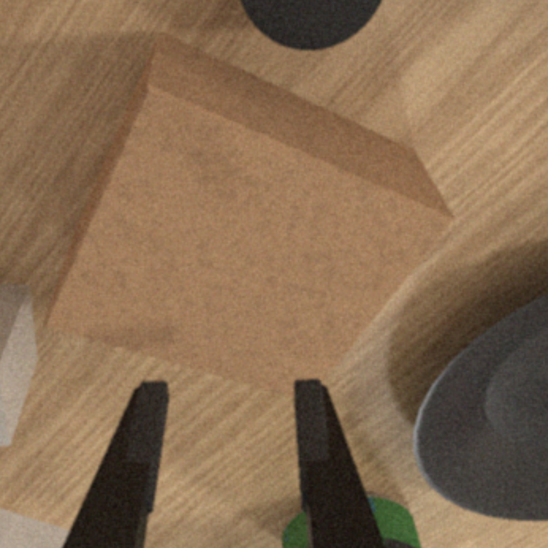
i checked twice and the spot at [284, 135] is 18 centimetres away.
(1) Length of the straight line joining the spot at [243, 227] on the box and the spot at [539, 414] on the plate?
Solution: Roughly 23.6 centimetres
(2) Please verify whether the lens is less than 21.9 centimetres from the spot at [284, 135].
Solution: Yep
